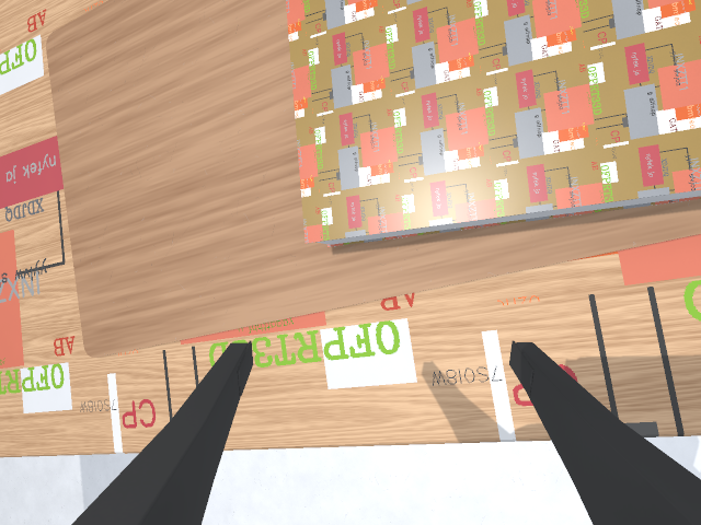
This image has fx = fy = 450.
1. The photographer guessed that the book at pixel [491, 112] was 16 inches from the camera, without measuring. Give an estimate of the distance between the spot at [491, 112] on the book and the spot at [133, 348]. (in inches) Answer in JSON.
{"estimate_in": 13}
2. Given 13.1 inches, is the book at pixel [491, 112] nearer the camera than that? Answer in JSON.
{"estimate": true}
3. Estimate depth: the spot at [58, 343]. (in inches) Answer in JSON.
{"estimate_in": 16.3}
